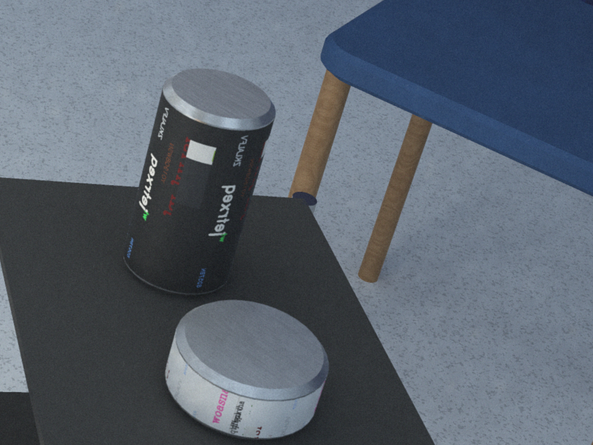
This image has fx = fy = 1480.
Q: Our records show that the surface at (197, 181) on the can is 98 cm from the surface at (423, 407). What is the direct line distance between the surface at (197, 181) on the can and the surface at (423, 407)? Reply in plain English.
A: The straight-line distance between the surface at (197, 181) on the can and the surface at (423, 407) is 98 cm.
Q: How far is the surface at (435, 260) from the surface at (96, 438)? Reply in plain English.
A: Going straight from the surface at (435, 260) to the surface at (96, 438) covers 134 cm.
